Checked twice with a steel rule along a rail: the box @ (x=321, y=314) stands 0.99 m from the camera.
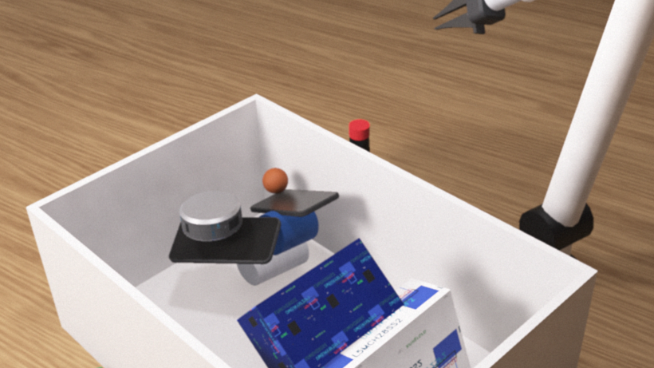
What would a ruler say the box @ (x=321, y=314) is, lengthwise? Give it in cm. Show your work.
Distance ≈ 99.0 cm (as stated)
Edges: (260, 355), (383, 274)
Apparent span = √((383 - 260)² + (355 - 274)²) = 147 px
Focal length ≈ 860 px
True span = distance · apparent span / focal length = 99.0 · 147 / 860 = 16.9 cm
